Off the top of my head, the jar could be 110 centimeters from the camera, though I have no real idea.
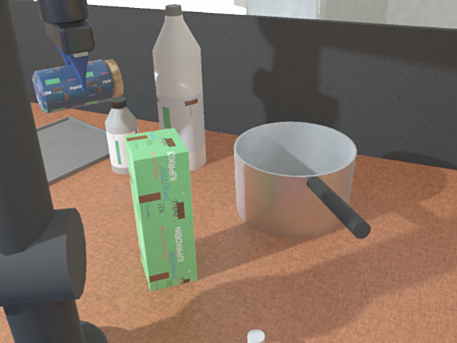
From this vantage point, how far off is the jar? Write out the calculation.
Real size: about 5.6 cm
Endpoints: (75, 71), (82, 106)
Size in the image = sqrt((82 - 75)^2 + (106 - 71)^2) = 36 px
Focal length: about 490 px
Depth = focal length * real size / size in the image = 490 * 5.6 / 36 = 76.2 cm
